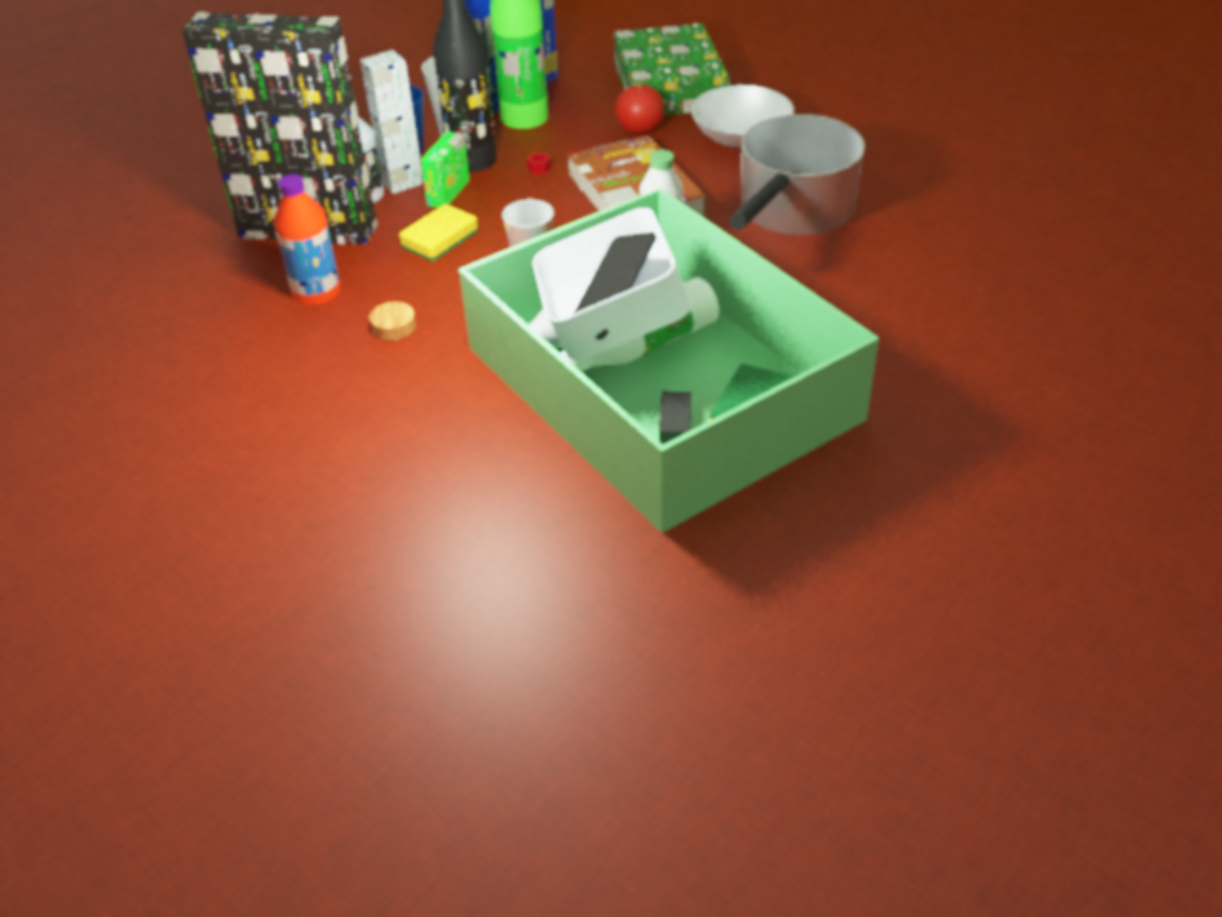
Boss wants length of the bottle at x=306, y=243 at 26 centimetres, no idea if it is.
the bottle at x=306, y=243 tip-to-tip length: 17 centimetres
